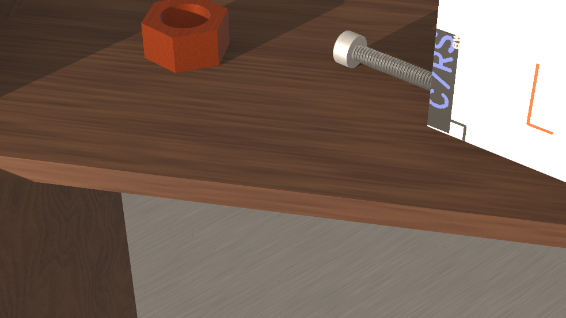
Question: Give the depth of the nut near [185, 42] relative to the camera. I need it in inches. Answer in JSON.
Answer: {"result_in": 12.8}

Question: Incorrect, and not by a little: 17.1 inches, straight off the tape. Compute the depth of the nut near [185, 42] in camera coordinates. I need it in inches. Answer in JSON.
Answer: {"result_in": 17.1}

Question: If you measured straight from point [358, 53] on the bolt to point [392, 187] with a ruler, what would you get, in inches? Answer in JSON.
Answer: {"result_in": 3.3}

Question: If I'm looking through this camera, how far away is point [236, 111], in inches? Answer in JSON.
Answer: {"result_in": 16.5}

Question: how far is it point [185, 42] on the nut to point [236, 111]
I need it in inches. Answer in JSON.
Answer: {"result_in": 1.6}

